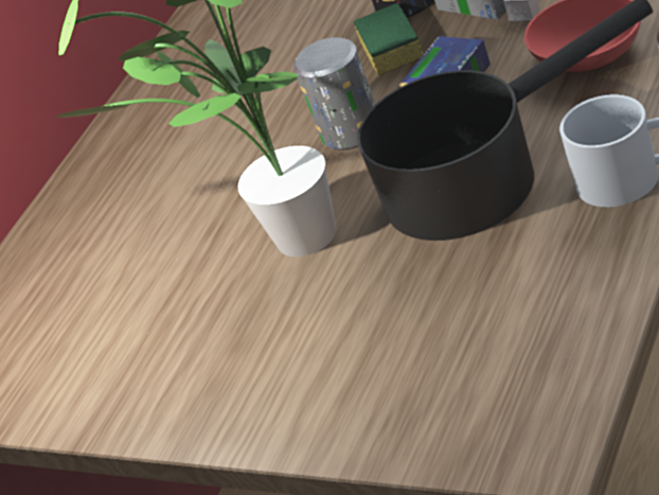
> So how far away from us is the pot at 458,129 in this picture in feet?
Approximately 5.8 ft.
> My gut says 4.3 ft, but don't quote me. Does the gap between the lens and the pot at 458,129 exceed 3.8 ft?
Yes.
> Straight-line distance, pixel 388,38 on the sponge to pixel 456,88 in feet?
Approximately 0.8 ft.
